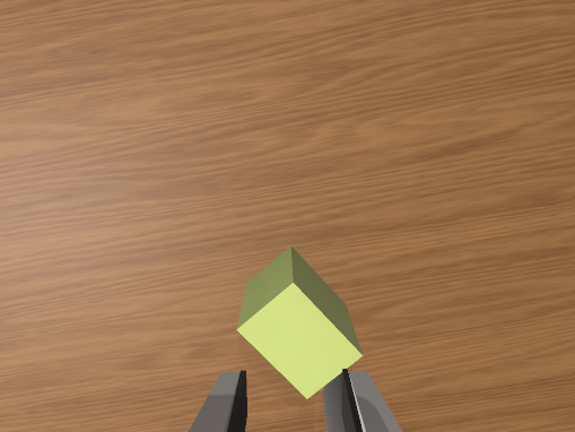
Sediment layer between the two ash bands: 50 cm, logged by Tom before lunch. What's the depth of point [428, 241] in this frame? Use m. The depth is 0.225 meters.
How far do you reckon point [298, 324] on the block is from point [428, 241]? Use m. Looks like 0.09 meters.
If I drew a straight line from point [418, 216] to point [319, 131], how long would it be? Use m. Straight line: 0.069 meters.
